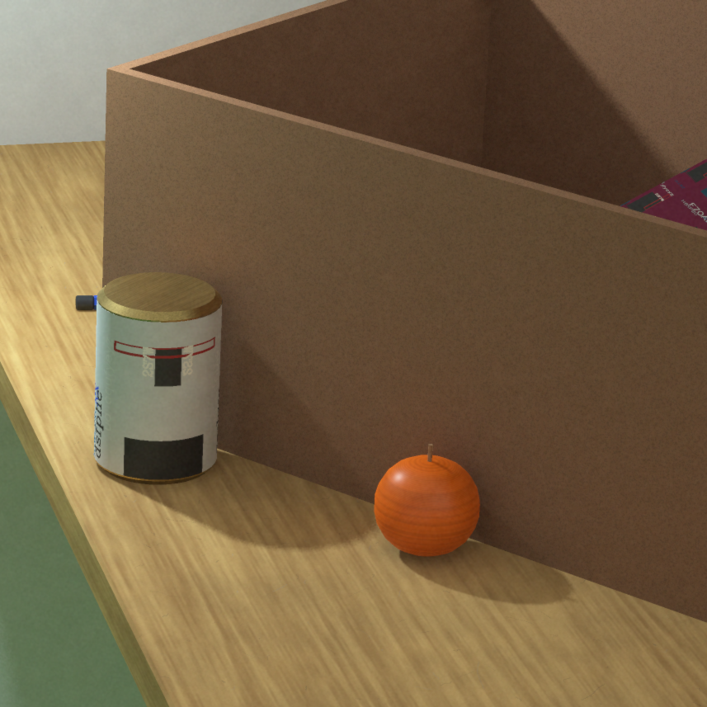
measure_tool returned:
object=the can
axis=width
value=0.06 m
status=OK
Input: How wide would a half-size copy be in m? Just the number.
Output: 0.03
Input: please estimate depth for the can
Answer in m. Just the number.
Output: 1.65
